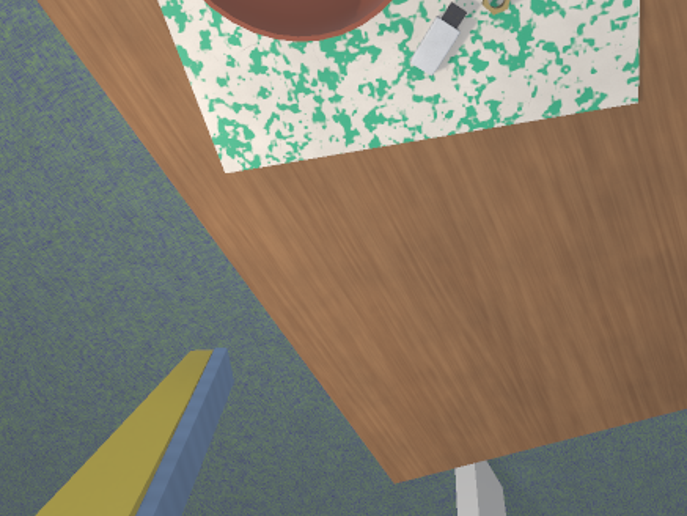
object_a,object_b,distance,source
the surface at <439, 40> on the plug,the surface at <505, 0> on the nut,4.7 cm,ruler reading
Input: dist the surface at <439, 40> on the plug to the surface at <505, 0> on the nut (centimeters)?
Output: 4.7 cm
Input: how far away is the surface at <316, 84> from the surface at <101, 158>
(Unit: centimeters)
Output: 127.1 cm
